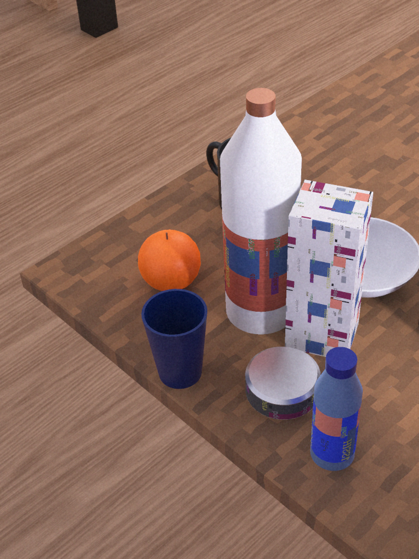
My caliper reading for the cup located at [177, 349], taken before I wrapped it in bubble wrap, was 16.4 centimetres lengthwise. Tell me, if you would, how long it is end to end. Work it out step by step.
Real size = 16.4 cm, as given
There's nothing to calculate: the length is 16.4 cm.
